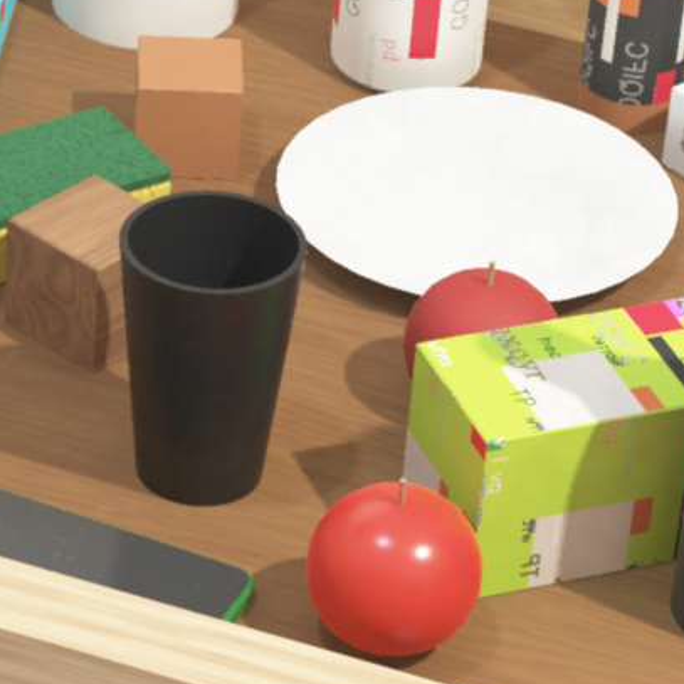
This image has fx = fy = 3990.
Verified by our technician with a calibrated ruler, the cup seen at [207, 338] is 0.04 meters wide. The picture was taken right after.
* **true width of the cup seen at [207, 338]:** 0.04 meters
